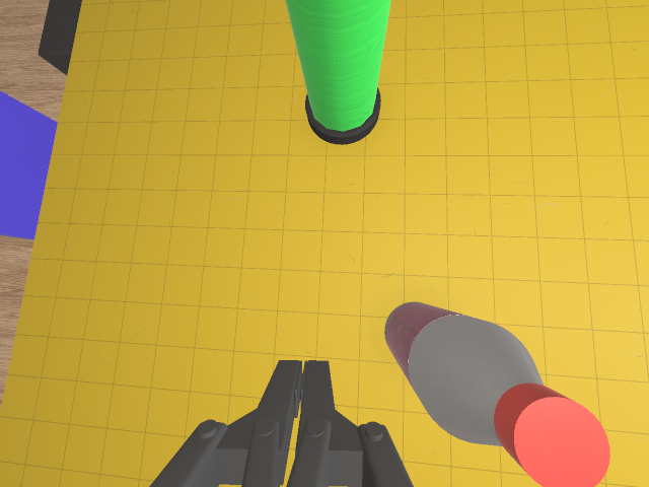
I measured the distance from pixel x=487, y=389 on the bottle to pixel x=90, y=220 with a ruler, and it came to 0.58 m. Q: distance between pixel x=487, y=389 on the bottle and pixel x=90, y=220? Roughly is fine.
Between pixel x=487, y=389 on the bottle and pixel x=90, y=220, the distance is 0.58 m.
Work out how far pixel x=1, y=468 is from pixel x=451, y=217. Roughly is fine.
Between pixel x=1, y=468 and pixel x=451, y=217, the distance is 0.77 m.
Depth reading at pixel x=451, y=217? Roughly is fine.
The z-distance from the camera to pixel x=451, y=217 is 0.4 m.
